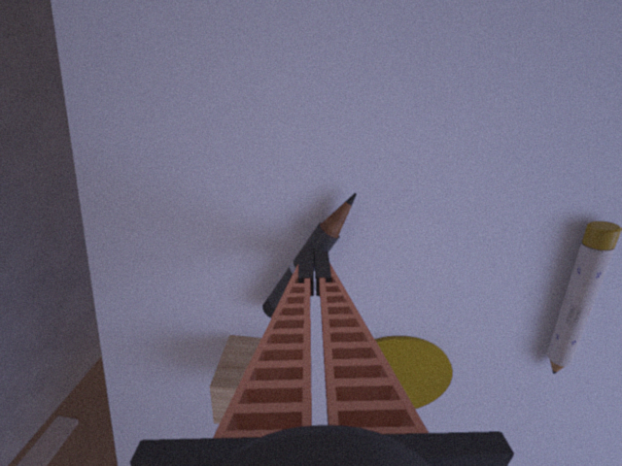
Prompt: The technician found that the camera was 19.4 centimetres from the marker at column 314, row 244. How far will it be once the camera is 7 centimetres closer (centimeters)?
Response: 12.4

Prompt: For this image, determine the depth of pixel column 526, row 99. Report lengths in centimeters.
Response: 16.3

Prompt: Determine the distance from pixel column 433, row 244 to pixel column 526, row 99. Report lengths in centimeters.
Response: 10.8

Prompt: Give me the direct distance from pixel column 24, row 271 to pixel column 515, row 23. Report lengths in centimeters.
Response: 93

